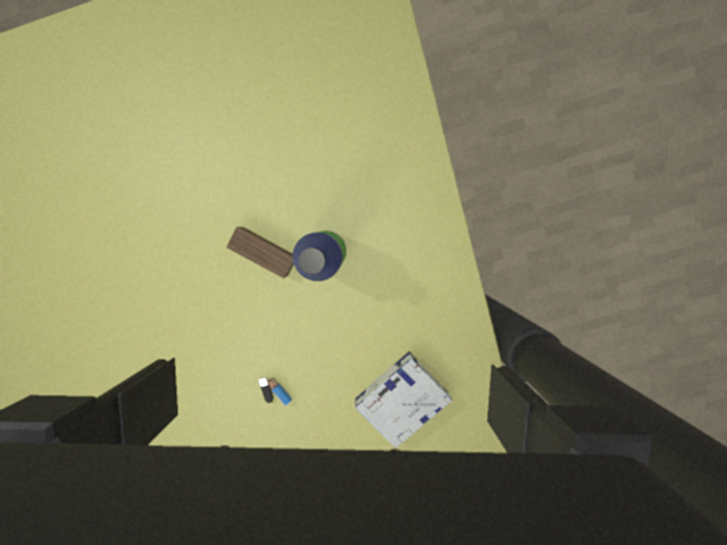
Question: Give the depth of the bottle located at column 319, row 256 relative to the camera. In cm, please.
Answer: 37.9 cm

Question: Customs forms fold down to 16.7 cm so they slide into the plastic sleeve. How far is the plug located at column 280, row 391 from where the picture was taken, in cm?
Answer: 54 cm

